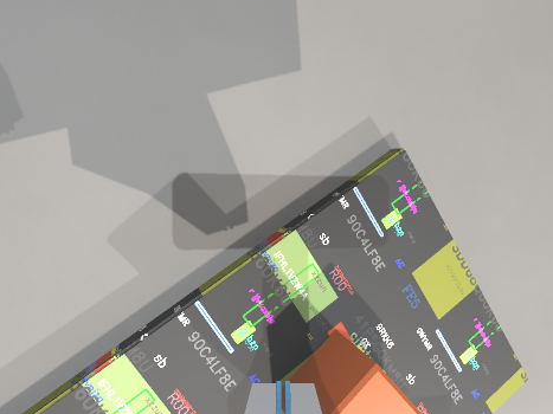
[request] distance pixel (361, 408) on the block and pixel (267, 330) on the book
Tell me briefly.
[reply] About 1.6 inches, straight-line.
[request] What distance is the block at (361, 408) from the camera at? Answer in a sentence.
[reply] The block at (361, 408) sits about 5.4 inches away.
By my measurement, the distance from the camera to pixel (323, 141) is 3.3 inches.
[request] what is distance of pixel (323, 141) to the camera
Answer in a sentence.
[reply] It's 3.3 inches away.
